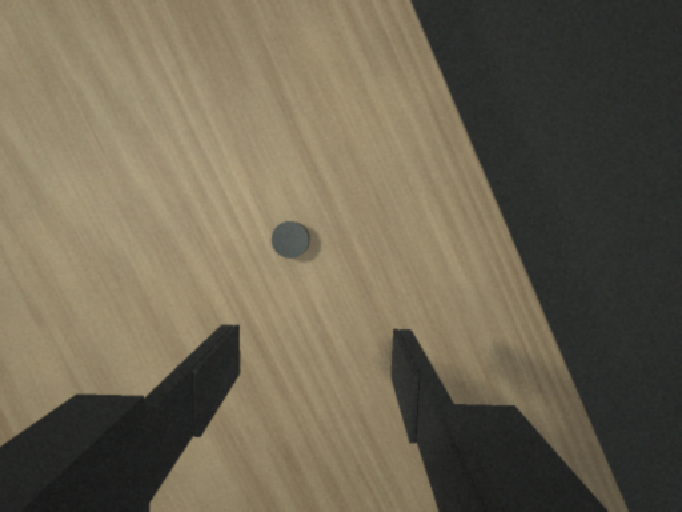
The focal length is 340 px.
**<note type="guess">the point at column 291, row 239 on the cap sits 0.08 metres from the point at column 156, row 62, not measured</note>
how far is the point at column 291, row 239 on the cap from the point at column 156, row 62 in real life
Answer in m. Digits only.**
0.16

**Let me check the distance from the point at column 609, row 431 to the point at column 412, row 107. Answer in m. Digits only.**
1.38

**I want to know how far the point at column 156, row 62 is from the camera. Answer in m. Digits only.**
0.25

